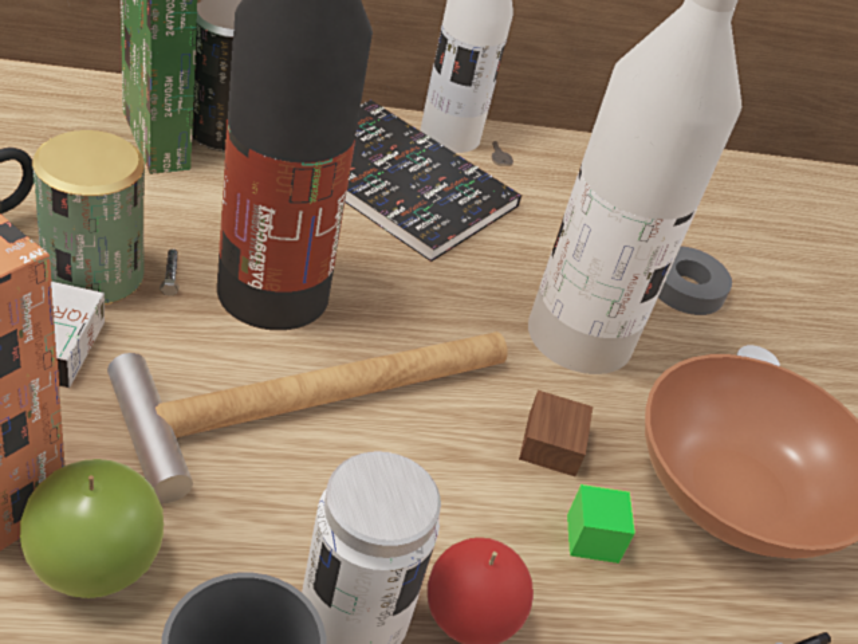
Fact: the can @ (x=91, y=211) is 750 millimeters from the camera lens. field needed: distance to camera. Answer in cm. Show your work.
Distance ≈ 75.0 cm (your figure)
So the depth is 75.0 cm.
